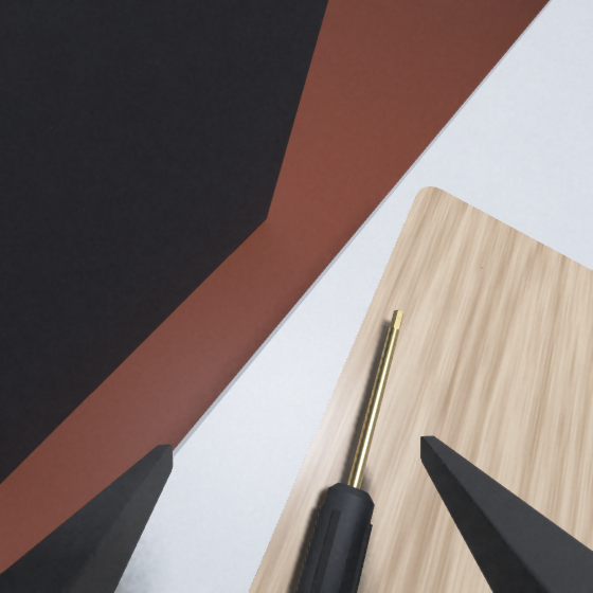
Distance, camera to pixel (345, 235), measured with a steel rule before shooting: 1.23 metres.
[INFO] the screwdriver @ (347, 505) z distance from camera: 0.14 metres
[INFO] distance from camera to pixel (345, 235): 1.23 metres
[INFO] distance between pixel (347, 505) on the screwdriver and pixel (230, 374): 0.89 metres
